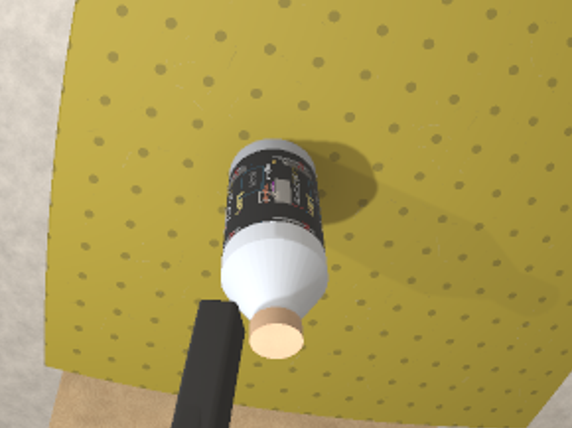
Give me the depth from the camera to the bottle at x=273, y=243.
roughly 37.6 centimeters
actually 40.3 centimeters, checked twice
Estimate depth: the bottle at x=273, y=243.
40.3 centimeters
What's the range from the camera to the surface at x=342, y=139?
roughly 50.7 centimeters
